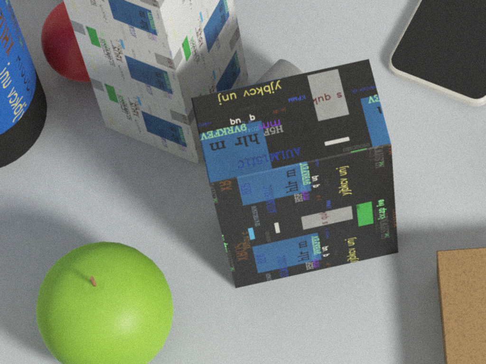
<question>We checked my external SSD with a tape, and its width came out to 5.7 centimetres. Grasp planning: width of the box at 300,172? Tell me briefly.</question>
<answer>Just about 10.5 centimetres.</answer>
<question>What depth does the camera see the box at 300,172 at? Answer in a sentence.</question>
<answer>I'd say 113.3 centimetres.</answer>
